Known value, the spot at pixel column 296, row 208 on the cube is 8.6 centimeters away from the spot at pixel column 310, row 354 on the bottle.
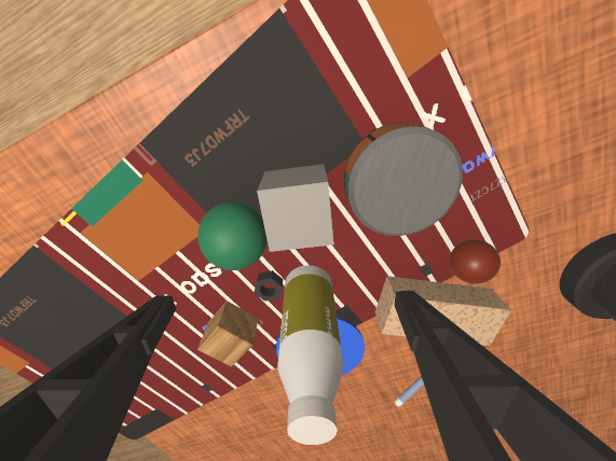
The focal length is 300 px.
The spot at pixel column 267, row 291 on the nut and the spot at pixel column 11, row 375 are 152.8 centimeters apart.
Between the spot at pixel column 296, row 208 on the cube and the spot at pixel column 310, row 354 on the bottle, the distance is 8.6 centimeters.
